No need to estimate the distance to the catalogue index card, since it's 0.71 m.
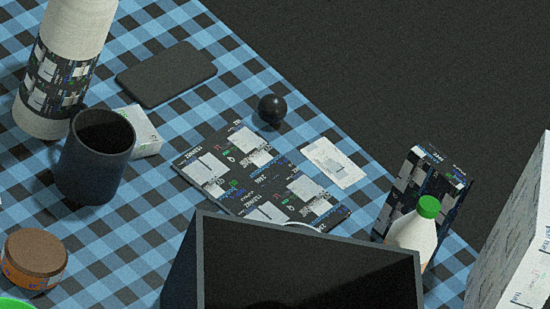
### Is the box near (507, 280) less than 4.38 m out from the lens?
yes

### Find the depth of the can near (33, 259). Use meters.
3.69 m

